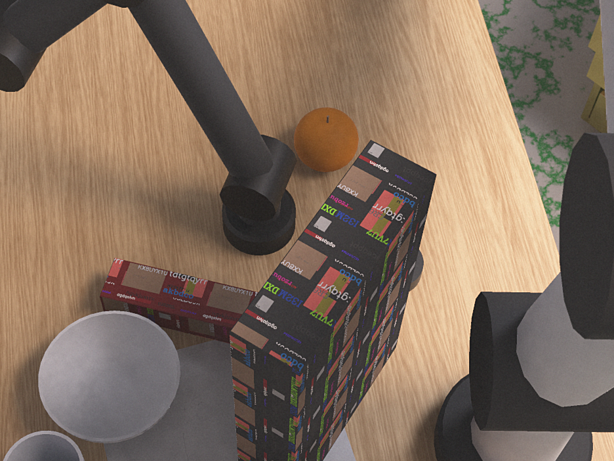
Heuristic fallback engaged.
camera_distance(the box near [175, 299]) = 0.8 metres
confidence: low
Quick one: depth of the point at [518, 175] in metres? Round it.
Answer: 1.23
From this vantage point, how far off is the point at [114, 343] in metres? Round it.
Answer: 1.09
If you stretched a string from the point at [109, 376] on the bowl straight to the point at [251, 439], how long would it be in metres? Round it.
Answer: 0.21
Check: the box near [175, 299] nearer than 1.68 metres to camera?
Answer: yes
